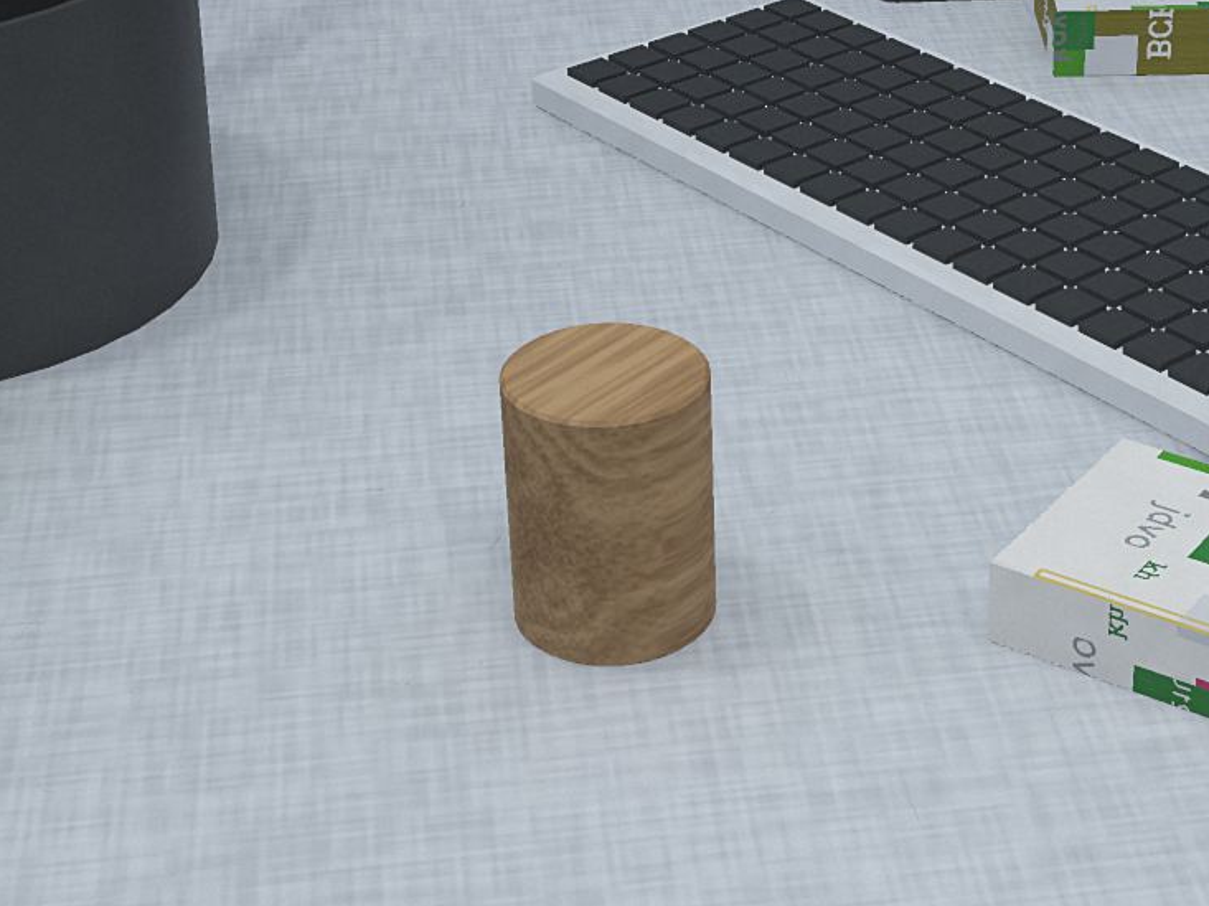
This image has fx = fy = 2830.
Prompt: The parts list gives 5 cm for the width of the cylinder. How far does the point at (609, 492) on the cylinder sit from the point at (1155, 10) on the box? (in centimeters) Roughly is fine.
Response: 41 cm

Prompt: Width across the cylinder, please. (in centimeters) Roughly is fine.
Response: 5 cm

